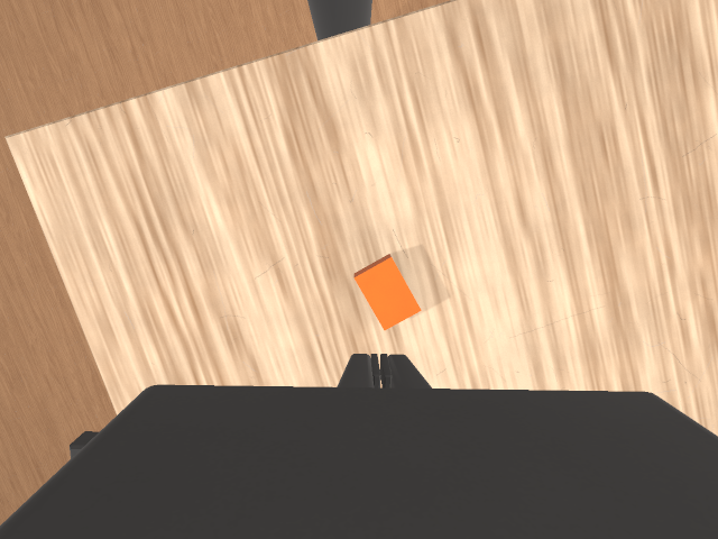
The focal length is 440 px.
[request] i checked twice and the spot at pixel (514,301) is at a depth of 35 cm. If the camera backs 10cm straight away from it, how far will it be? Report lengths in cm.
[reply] 45
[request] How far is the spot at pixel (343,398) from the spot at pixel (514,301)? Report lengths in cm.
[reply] 30
